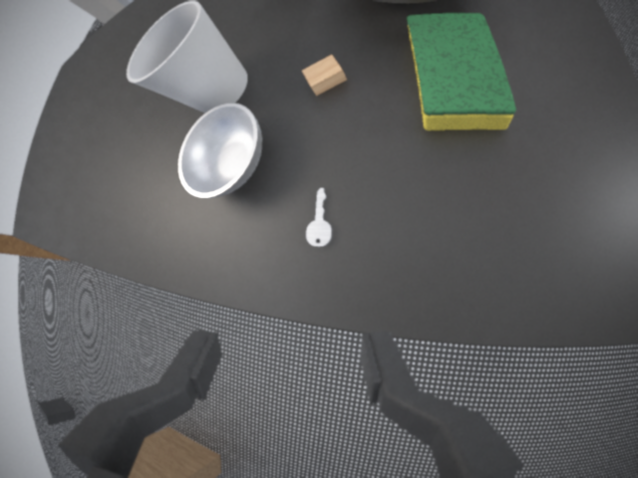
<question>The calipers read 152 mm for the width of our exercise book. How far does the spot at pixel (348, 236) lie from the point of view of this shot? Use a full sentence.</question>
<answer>Measured from the camera, the spot at pixel (348, 236) is 208 mm away.</answer>
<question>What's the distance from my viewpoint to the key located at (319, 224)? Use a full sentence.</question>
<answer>The camera sees the key located at (319, 224) at a depth of 212 mm.</answer>
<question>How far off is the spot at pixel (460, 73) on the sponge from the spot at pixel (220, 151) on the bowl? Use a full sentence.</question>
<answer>From the spot at pixel (220, 151) on the bowl to the spot at pixel (460, 73) on the sponge it is 214 mm.</answer>
